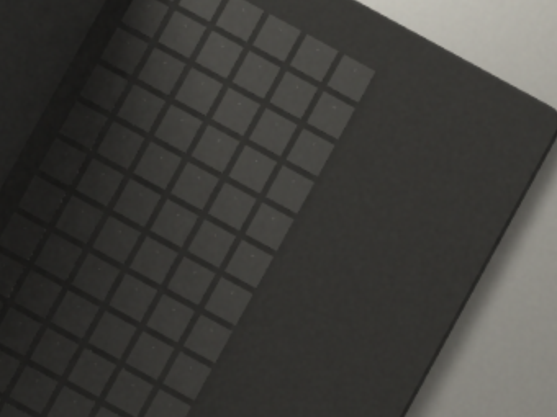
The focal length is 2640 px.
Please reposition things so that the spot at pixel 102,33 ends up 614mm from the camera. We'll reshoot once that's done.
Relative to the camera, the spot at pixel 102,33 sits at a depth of 1186mm.
